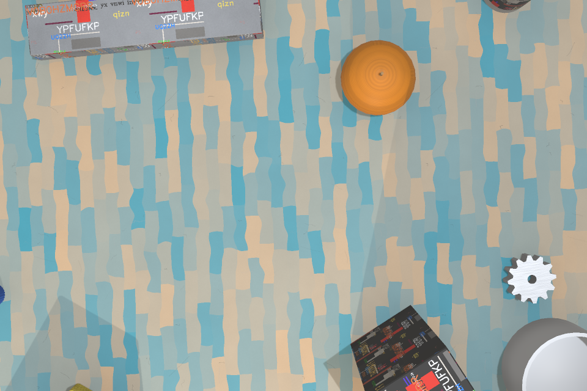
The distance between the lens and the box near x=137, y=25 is 80.7 cm.
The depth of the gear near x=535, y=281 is 82.8 cm.
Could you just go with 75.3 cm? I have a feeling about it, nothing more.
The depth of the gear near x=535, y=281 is 82.8 cm.
